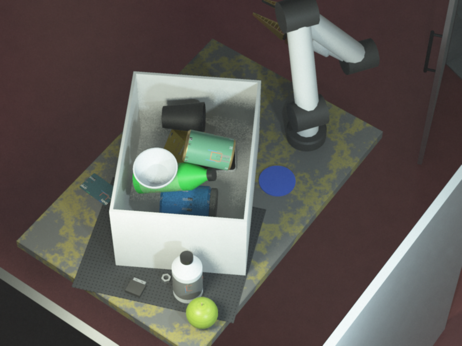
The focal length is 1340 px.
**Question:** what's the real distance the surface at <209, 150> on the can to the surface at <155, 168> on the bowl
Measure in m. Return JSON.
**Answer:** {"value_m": 0.14}

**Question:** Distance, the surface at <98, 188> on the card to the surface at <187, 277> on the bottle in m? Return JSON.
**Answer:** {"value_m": 0.4}

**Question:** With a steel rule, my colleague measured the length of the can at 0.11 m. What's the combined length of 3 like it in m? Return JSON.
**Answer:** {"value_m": 0.33}

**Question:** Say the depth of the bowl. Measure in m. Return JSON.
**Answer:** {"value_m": 3.04}

